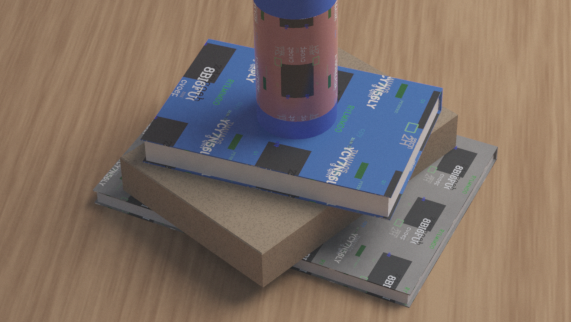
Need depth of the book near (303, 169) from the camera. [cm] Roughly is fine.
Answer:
100
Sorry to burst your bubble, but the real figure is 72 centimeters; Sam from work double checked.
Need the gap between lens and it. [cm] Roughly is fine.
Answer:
72
